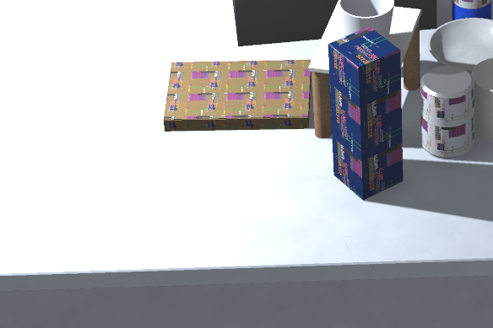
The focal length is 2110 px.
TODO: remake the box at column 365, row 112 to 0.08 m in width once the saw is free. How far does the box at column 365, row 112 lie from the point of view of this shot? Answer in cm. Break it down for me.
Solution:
Real size ≈ 9.5 cm
Edge pixels: (331, 114), (401, 111)
Size in the image = √((401 − 331)² + (114 − 111)²) = 70 px
Depth = focal length × real size / size in the image = 2110 × 9.5 / 70 = 286.4 cm
